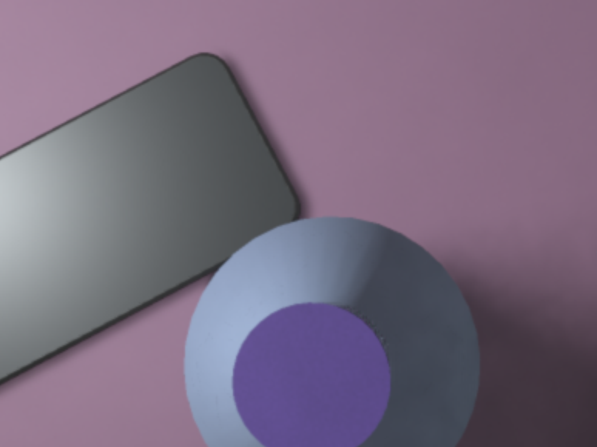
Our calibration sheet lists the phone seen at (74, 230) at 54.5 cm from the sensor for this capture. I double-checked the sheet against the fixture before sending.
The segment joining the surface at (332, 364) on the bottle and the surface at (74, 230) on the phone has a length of 27.4 cm.
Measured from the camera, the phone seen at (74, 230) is 54.5 cm away.
